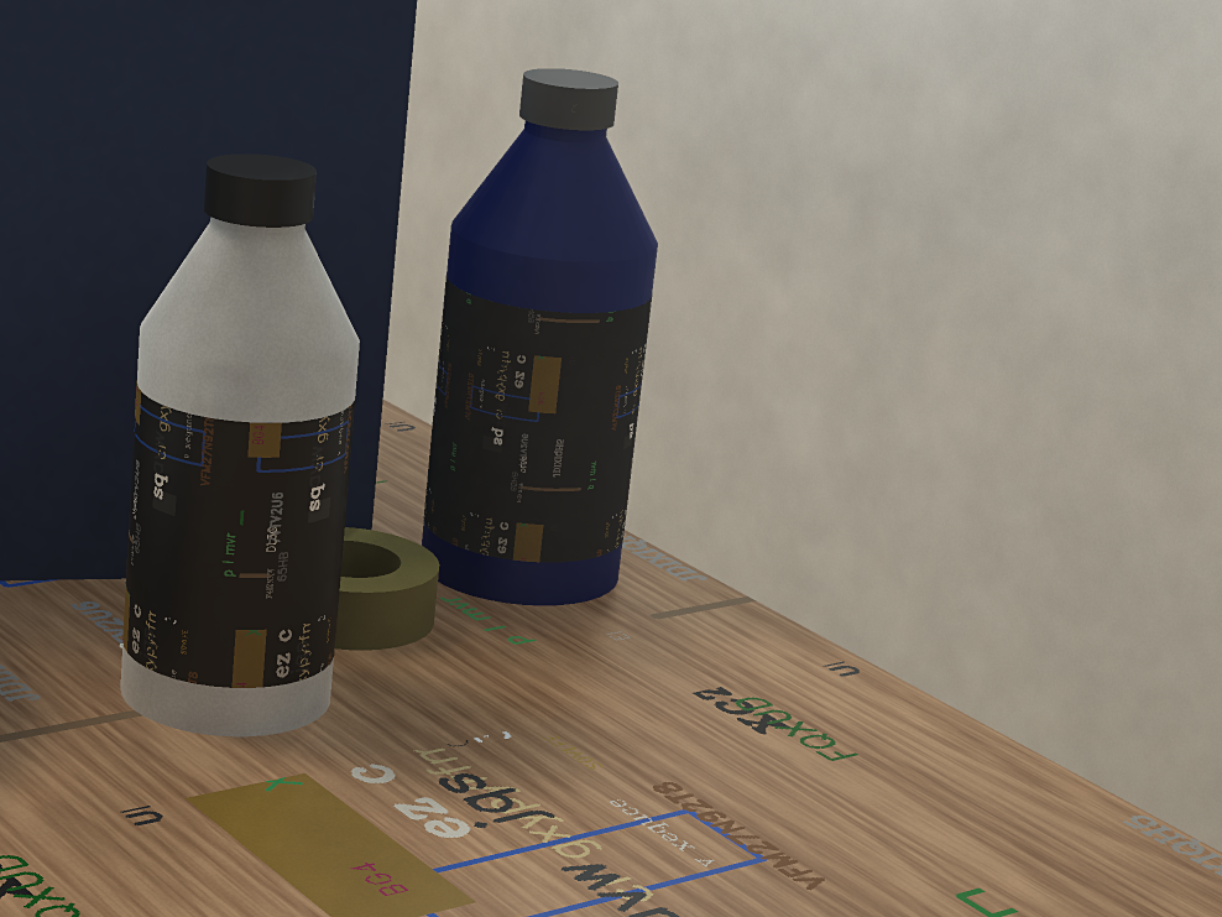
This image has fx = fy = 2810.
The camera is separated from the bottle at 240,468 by 76.4 cm.
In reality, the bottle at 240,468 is 6 cm wide.
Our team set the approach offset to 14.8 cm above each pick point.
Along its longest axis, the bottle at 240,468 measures 16.2 cm.
